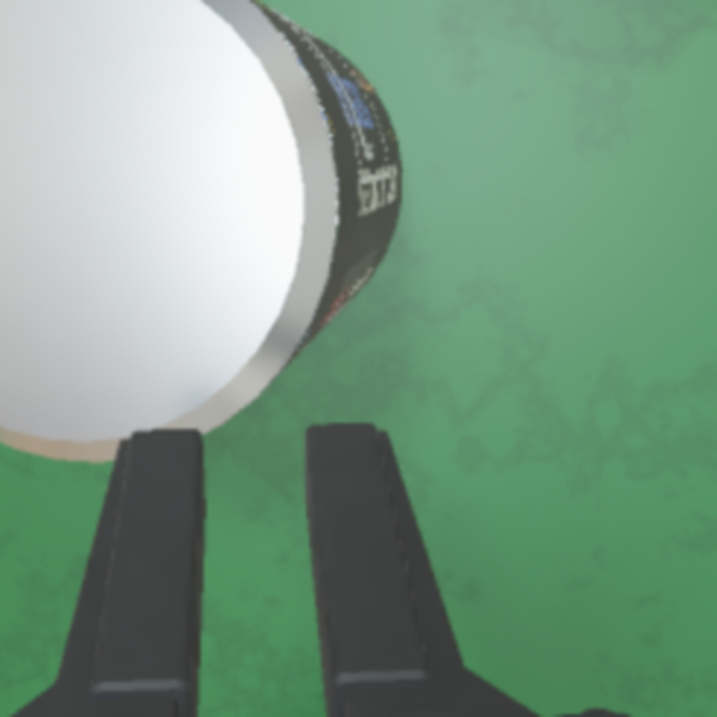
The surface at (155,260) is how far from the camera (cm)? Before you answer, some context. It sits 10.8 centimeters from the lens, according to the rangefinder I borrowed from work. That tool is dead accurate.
10.8 centimeters
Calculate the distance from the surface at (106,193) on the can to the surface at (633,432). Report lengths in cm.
11.4 centimeters
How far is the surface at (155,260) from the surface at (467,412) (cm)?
9.6 centimeters
